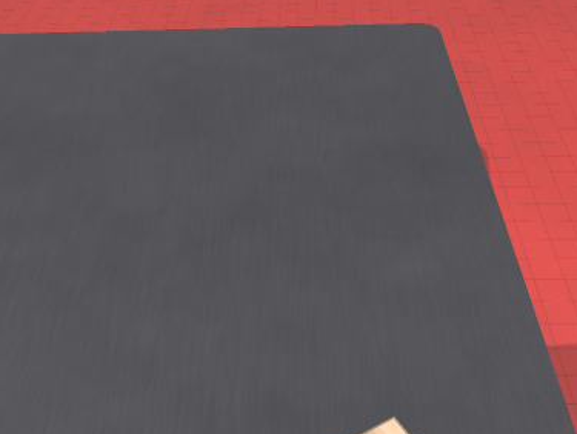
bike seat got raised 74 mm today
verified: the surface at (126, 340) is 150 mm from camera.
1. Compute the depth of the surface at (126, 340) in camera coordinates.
150 mm.
